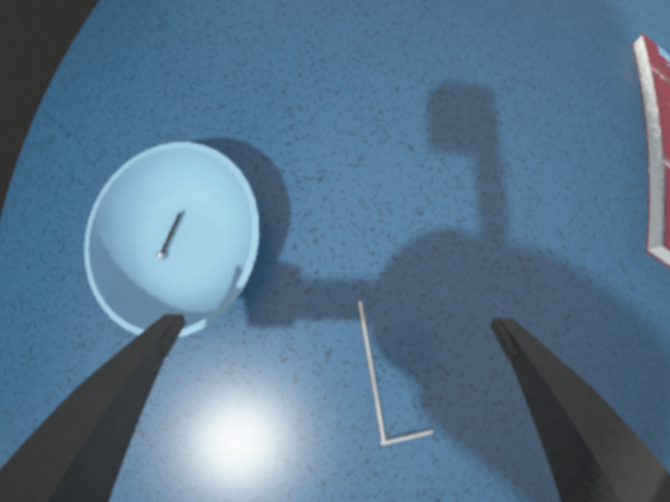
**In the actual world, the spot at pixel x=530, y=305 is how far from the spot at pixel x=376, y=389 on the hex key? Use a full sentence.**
As the crow flies, the spot at pixel x=376, y=389 on the hex key to the spot at pixel x=530, y=305 is 0.098m.

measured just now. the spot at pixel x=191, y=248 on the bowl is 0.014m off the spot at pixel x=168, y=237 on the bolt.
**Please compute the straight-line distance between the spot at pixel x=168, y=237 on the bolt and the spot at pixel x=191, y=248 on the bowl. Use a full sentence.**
As the crow flies, the spot at pixel x=168, y=237 on the bolt to the spot at pixel x=191, y=248 on the bowl is 0.014m.

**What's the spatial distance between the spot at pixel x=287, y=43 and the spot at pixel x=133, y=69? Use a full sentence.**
Measured point to point, the spot at pixel x=287, y=43 and the spot at pixel x=133, y=69 are 0.116m apart.

